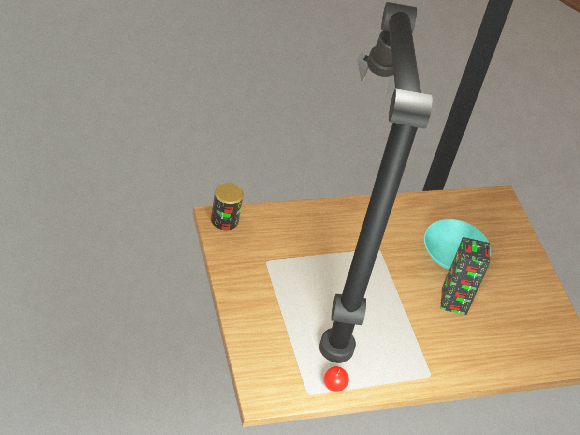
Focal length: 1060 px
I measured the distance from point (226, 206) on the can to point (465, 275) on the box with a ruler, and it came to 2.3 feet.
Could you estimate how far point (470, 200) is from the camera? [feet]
11 feet
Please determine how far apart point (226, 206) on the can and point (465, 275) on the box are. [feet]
2.3 feet
